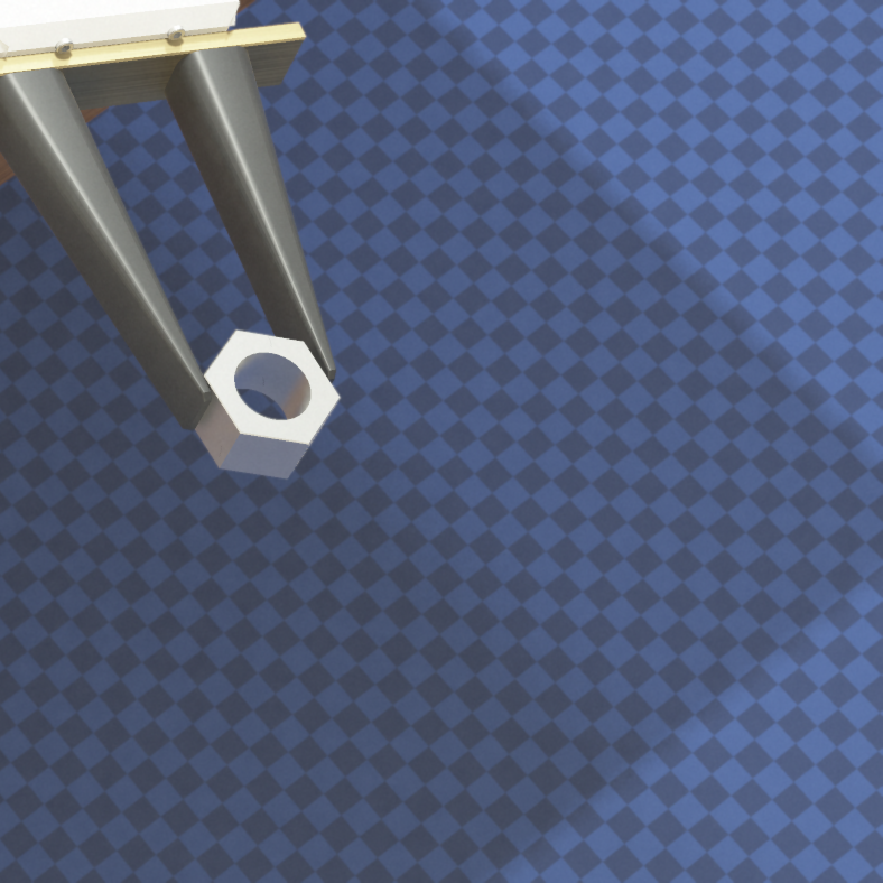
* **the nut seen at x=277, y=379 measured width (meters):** 0.03
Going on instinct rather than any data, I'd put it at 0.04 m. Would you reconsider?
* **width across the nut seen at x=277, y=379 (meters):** 0.03
